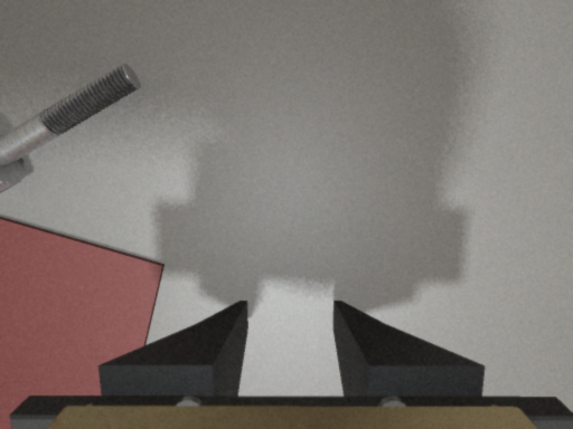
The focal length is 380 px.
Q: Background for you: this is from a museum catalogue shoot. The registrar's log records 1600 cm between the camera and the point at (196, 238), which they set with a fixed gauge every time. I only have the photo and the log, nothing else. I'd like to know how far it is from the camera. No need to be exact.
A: 1600 cm can't be right. It looks like about 13 cm.
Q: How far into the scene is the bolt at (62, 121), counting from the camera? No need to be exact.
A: 11 cm.
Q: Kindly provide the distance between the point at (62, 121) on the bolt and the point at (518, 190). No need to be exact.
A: 14 cm.
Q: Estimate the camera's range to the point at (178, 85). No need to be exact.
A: 12 cm.
